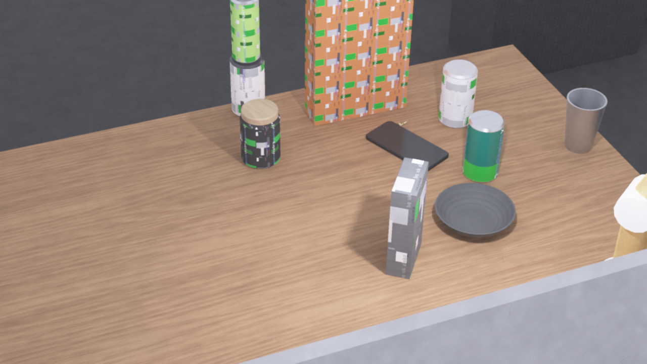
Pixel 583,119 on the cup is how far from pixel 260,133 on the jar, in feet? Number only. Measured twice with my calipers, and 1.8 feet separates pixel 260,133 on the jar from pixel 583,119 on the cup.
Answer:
1.8
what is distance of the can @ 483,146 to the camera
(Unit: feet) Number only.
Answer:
6.2
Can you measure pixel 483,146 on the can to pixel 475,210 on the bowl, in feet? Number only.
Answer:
0.3
